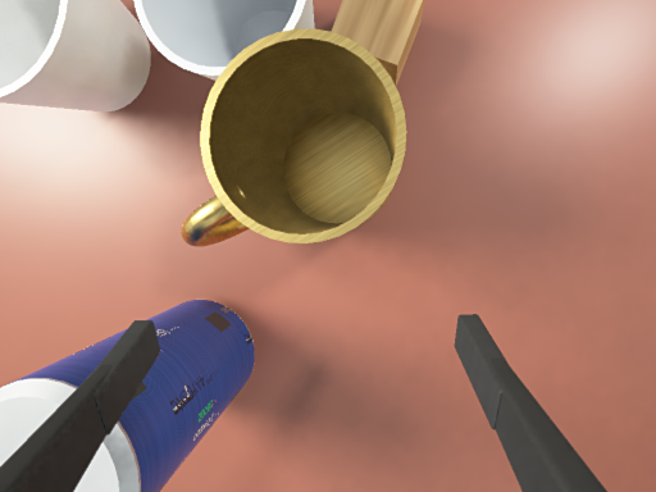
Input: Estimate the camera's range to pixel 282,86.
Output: 15.9 cm.
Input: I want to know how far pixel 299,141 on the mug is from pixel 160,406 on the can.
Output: 15 cm.
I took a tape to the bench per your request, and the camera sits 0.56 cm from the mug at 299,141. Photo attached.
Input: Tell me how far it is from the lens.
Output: 0.56 cm can't be right. It looks like about 22.2 cm.
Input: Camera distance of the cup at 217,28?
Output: 20.5 cm.
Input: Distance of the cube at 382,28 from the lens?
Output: 18 cm.
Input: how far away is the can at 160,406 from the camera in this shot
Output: 14.4 cm.
